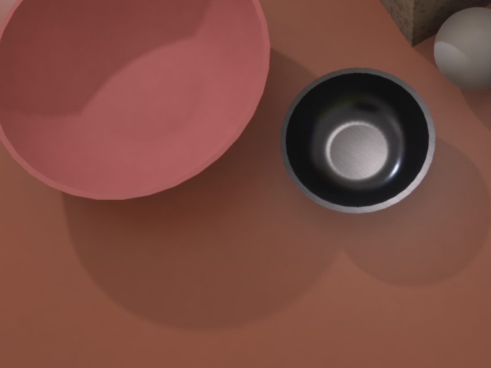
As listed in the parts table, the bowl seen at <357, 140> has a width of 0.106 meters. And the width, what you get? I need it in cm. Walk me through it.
True size = 10.6 cm (your figure)
There's nothing to calculate: the width is 10.6 cm.
